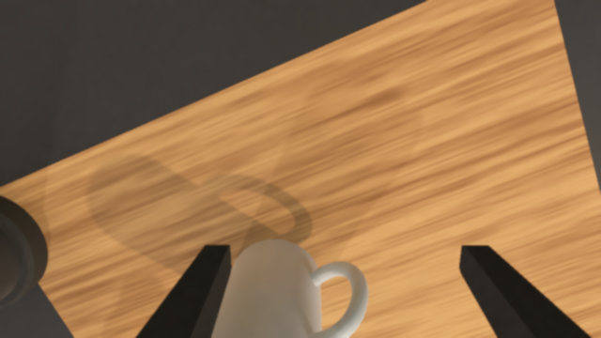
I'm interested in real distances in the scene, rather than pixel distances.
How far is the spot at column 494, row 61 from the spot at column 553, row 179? Approximately 0.096 meters.
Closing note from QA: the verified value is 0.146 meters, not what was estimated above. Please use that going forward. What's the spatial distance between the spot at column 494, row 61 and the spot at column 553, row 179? 0.146 meters.
